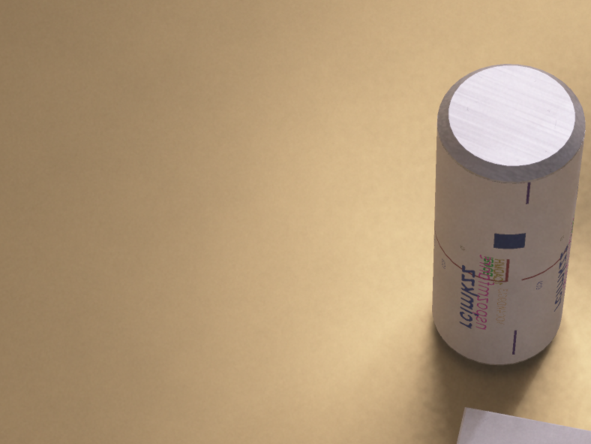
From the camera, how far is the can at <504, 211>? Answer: approx. 72.9cm
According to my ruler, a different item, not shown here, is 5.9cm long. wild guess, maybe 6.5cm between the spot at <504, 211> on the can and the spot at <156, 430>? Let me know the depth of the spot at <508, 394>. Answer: approx. 81.4cm
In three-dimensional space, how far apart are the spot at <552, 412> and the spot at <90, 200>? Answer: approx. 21.9cm
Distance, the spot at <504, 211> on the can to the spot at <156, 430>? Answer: approx. 17.7cm
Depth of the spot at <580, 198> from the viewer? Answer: approx. 86.7cm
